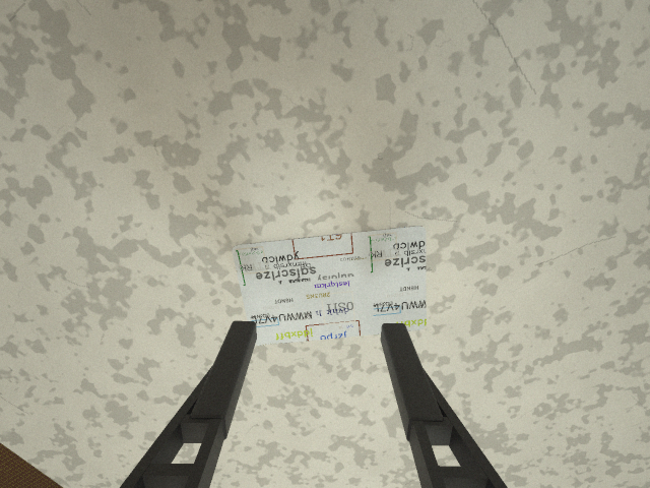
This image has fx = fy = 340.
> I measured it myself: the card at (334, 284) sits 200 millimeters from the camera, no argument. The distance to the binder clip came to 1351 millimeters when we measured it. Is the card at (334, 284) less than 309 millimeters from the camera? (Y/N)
Y
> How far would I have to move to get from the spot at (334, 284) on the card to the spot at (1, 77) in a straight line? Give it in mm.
It comes to 194 millimeters.
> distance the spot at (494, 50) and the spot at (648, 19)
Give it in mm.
69 millimeters
